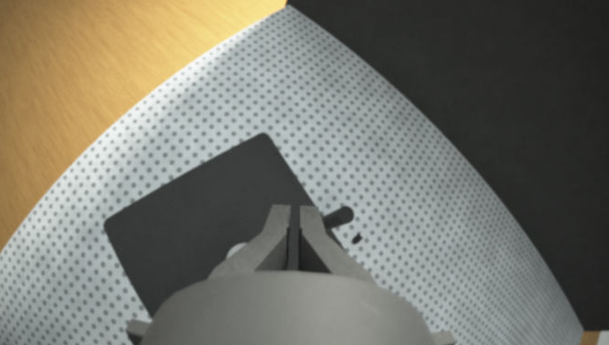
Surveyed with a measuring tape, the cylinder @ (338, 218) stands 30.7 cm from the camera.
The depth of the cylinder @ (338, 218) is 30.7 cm.
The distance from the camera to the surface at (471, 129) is 43.3 cm.
